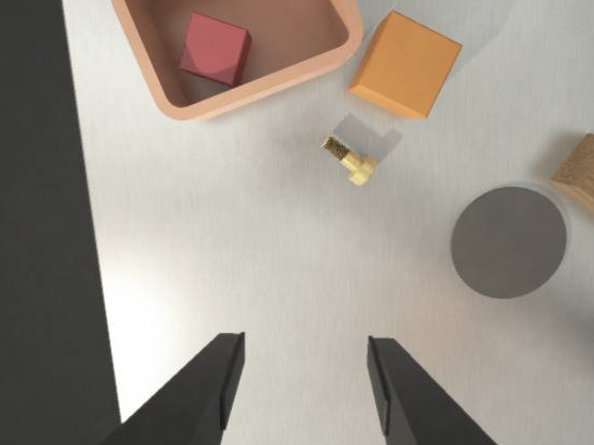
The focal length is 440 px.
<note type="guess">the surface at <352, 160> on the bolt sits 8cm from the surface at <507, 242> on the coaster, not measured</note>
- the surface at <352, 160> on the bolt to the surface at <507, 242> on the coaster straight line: 14cm.
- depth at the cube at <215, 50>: 28cm.
